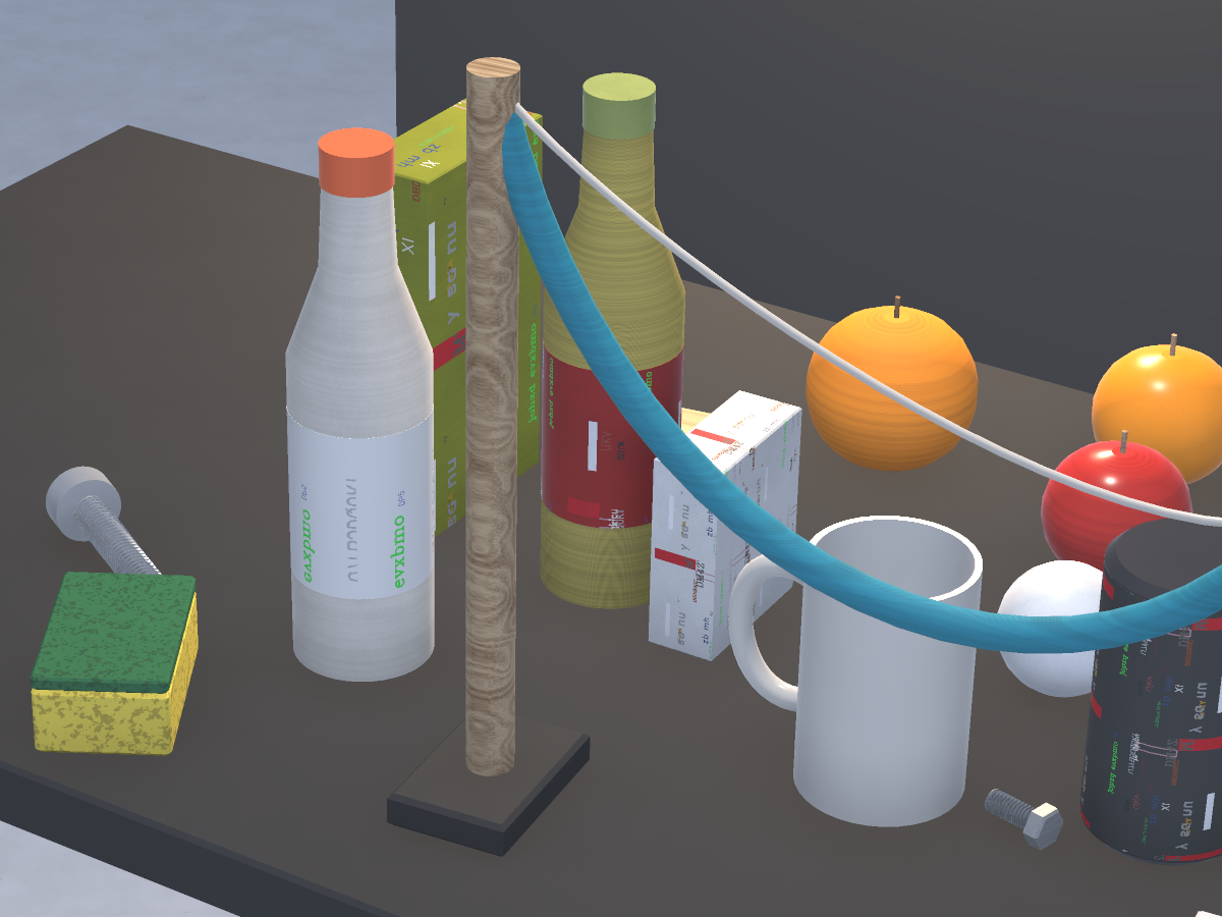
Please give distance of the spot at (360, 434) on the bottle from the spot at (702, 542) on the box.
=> 0.5ft.
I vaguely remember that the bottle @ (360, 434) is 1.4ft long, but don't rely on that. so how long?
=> 0.8ft.
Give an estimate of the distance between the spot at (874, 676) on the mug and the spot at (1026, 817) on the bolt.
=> 0.3ft.
